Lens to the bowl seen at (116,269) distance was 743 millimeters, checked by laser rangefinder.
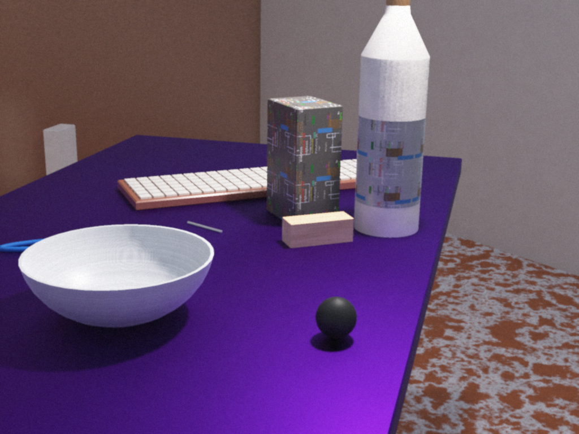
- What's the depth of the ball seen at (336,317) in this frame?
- approximately 632 millimeters
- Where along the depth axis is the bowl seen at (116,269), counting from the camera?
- 743 millimeters
